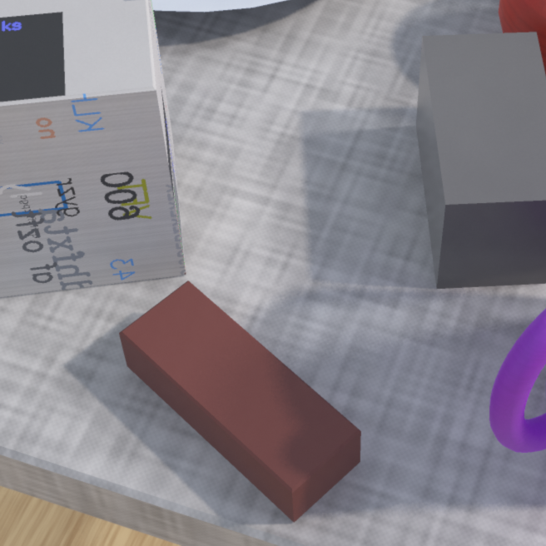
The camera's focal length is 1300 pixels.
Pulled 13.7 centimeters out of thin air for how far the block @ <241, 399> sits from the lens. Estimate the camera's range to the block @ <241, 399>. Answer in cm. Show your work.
Actual size ≈ 3.4 cm
Edges: (203, 436), (276, 358)
Size in the image = sqrt((276 - 203)^2 + (436 - 358)^2) = 107 px
Depth = focal length * actual size / size in the image = 1300 * 3.4 / 107 = 41.3 cm
